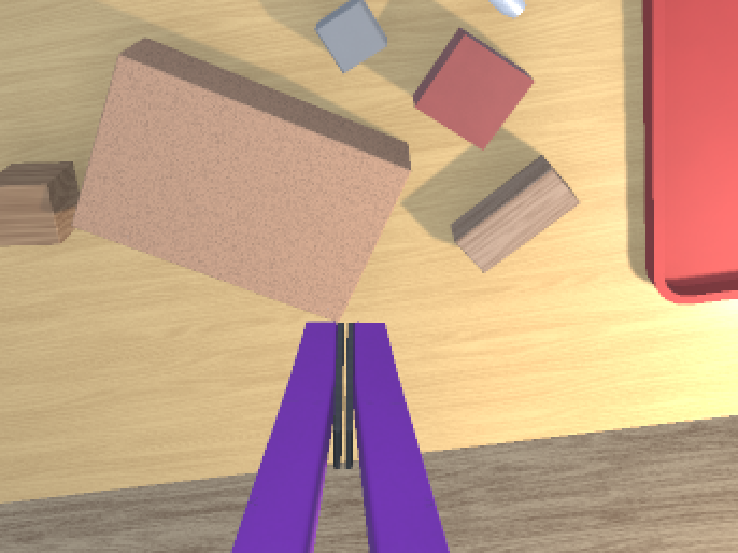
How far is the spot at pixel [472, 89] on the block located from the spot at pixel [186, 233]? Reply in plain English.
The straight-line distance between the spot at pixel [472, 89] on the block and the spot at pixel [186, 233] is 19.3 cm.
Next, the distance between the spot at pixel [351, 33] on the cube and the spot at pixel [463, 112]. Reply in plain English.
Taking depth into account, the spot at pixel [351, 33] on the cube and the spot at pixel [463, 112] are 8.2 cm apart.
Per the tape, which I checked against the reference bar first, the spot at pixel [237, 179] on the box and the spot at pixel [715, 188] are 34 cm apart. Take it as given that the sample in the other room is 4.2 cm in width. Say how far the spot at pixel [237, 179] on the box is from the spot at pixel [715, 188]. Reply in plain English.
From the spot at pixel [237, 179] on the box to the spot at pixel [715, 188] it is 34 cm.
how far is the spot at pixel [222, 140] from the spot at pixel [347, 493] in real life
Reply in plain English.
The vector from the spot at pixel [347, 493] to the spot at pixel [222, 140] has a length of 55.5 cm.
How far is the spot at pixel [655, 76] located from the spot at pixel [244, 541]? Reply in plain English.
The direct distance between the spot at pixel [655, 76] and the spot at pixel [244, 541] works out to 42.9 cm.
